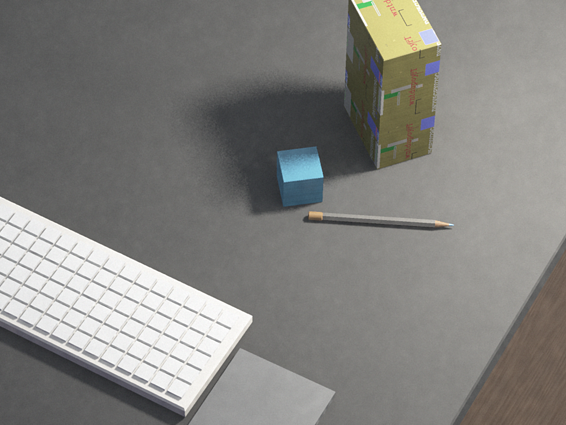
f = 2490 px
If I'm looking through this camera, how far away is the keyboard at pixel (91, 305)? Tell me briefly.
Maybe 248 cm.
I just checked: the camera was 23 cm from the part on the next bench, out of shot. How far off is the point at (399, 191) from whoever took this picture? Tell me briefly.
Close to 259 cm.
